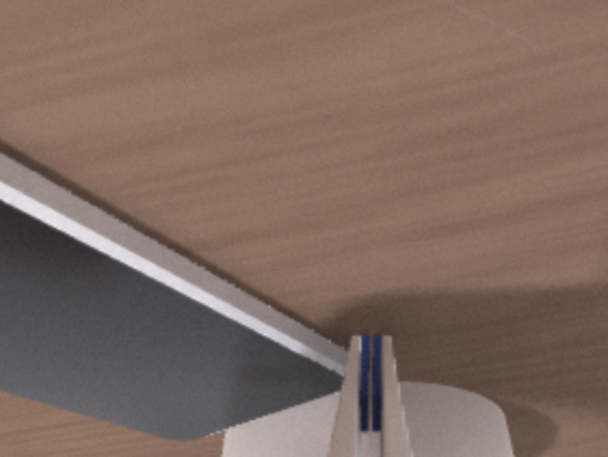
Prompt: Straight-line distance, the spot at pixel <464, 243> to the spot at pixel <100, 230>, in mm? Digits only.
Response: 74

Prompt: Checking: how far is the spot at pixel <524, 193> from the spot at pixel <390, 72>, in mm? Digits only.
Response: 42

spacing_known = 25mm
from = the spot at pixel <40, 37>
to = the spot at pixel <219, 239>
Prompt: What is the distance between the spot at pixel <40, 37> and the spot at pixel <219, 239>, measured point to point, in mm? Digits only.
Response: 25

